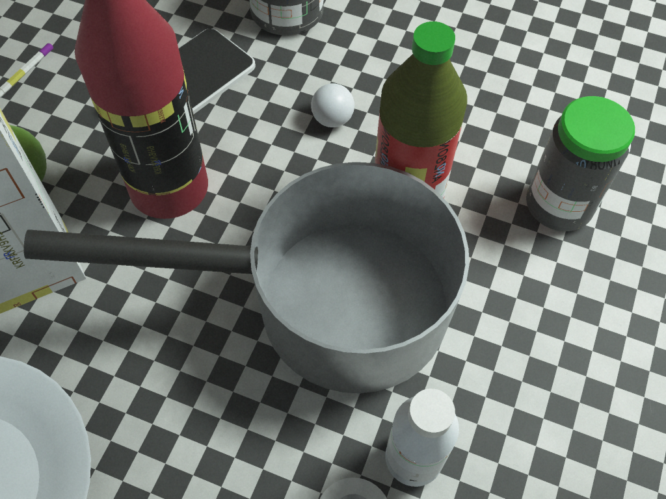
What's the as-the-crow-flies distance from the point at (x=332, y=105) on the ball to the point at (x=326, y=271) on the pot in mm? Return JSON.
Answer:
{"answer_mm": 167}
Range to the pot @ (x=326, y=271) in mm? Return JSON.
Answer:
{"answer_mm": 701}
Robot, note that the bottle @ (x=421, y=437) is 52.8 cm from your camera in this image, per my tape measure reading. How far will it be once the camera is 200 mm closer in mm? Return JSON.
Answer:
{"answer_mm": 328}
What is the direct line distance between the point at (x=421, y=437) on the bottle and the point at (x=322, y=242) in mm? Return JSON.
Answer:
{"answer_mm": 240}
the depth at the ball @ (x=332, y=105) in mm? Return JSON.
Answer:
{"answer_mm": 752}
